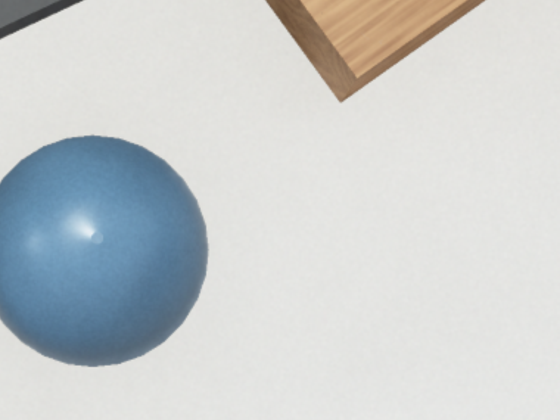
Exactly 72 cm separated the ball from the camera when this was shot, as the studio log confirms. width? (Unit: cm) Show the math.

Depth = 72.0 cm (as stated)
Opposite edges: (11, 169), (173, 330)
Apparent size = √((173 − 11)² + (330 − 169)²) = 228 px
Focal length ≈ 4190 px
Actual size = depth × apparent size / focal length = 72.0 × 228 / 4190 = 3.9 cm
